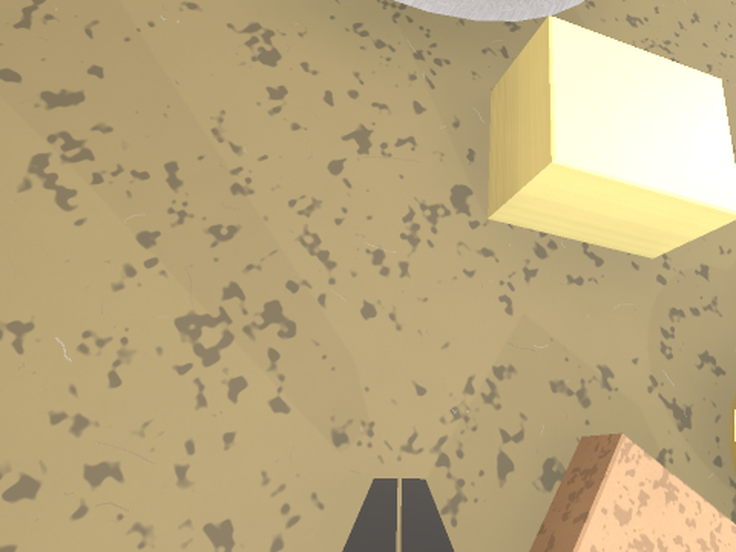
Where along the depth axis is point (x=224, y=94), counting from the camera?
About 176mm
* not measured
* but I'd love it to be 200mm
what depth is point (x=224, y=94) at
About 176mm
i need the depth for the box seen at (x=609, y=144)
About 159mm
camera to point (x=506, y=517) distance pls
About 156mm
